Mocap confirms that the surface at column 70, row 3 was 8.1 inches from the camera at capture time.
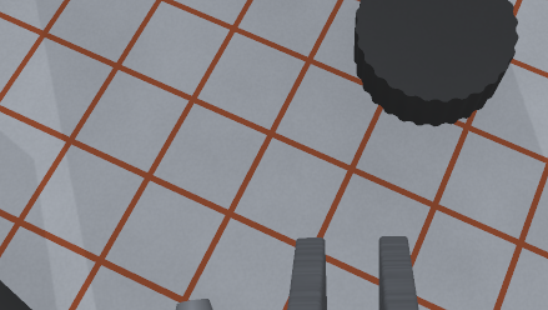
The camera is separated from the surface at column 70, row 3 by 8.1 inches.
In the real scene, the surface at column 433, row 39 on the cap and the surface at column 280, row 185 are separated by 2.2 inches, point to point.
